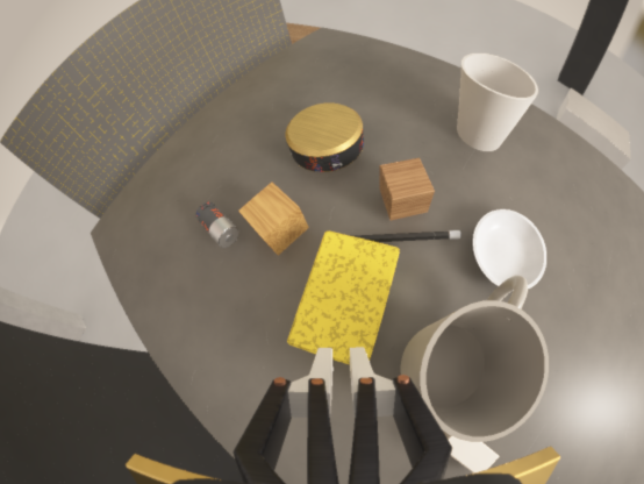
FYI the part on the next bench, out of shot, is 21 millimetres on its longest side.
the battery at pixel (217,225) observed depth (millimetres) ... 262
